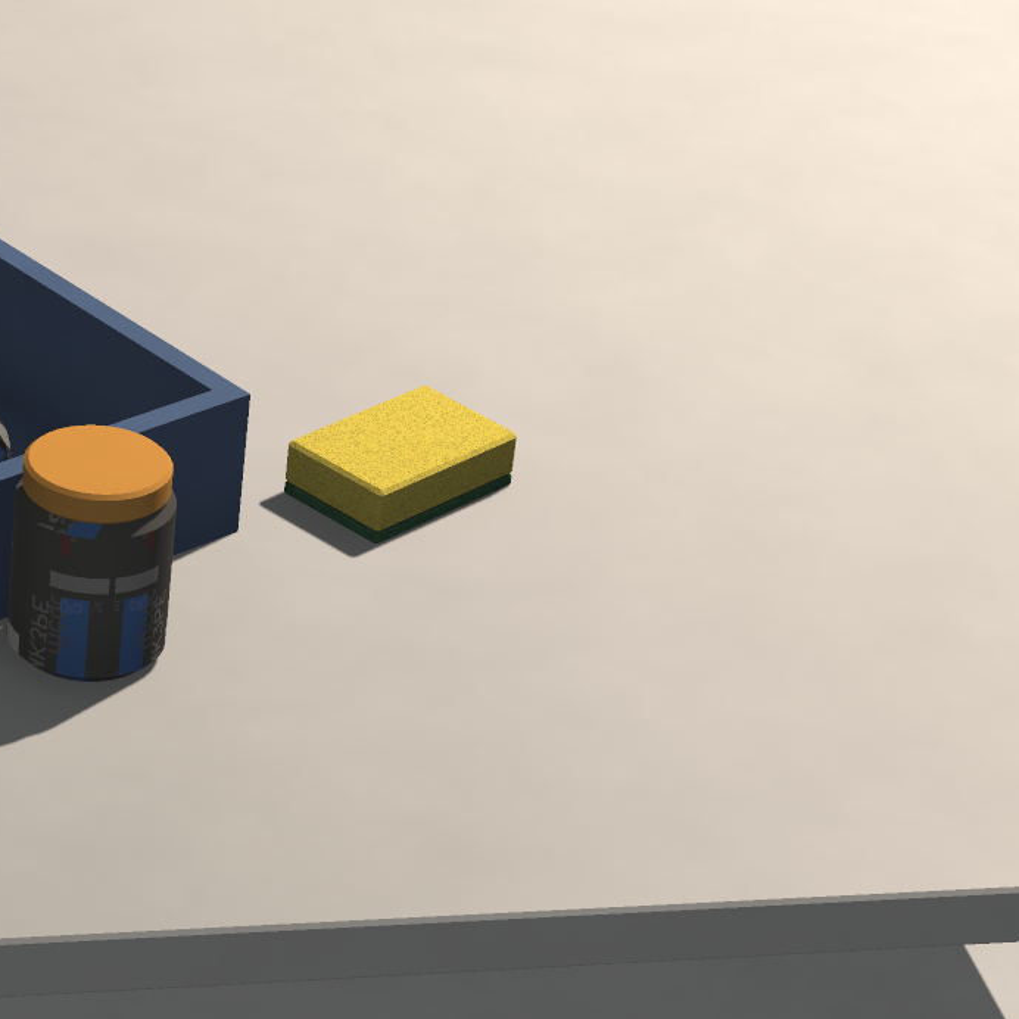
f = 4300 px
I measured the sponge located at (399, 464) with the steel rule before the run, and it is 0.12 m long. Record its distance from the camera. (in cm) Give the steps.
Real size ~ 12.0 cm (as stated)
Edges: (305, 504), (496, 424)
Size in pixels = sqrt((496 - 305)**2 + (504 - 424)**2) = 207 px
Distance = focal length * real size / size in pixels = 4300 * 12.0 / 207 = 249.3 cm
